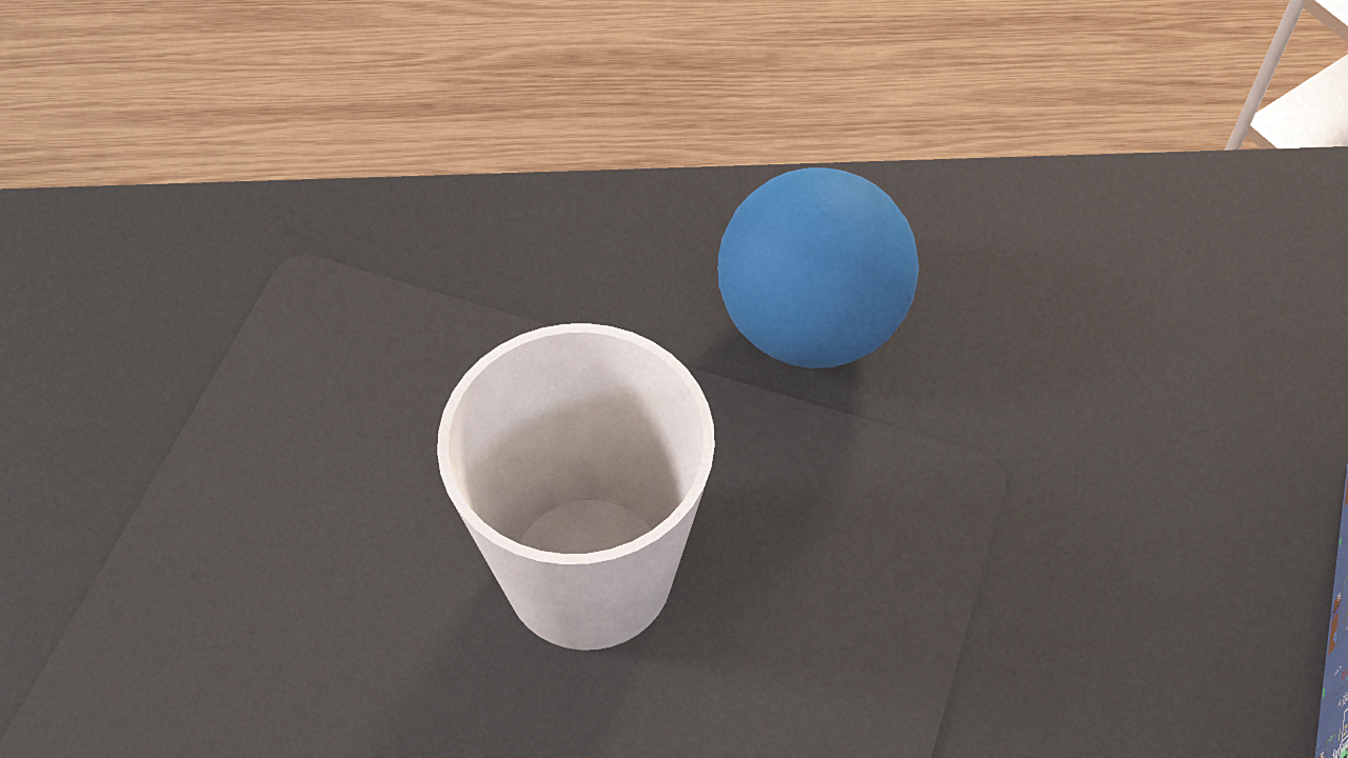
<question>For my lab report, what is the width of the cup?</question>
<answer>Probably around 2.9 inches.</answer>
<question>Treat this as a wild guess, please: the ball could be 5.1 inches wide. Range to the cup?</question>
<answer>About 21.1 inches.</answer>
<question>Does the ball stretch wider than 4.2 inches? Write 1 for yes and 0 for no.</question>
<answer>0</answer>
